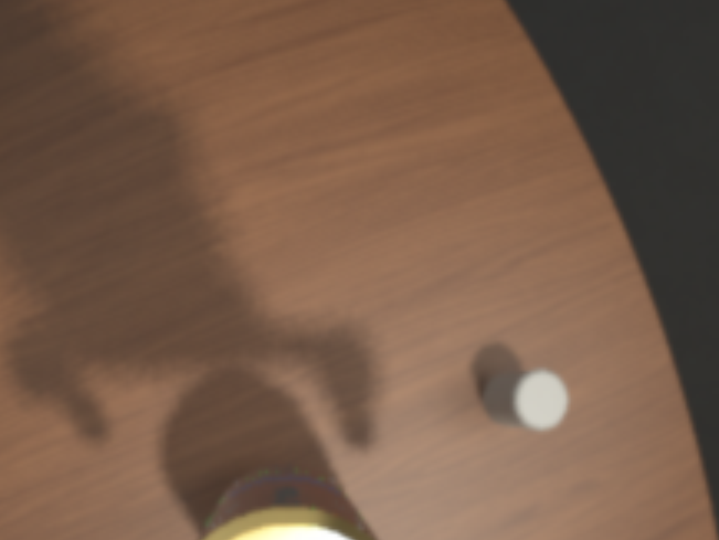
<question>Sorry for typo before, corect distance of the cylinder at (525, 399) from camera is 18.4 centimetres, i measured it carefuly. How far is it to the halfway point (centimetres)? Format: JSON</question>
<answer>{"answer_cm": 9.2}</answer>
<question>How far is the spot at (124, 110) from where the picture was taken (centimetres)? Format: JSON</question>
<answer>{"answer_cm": 22.2}</answer>
